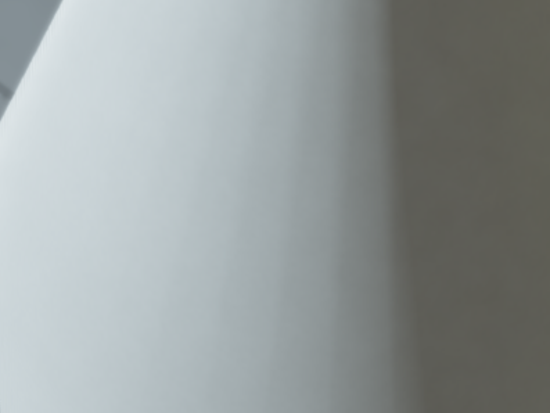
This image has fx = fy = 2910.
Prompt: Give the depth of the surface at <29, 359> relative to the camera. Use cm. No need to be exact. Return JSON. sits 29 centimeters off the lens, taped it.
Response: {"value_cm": 29}

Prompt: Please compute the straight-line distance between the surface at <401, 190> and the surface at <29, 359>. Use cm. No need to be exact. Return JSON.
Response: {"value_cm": 5}

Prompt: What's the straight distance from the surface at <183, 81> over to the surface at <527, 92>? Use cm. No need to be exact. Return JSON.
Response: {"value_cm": 3}

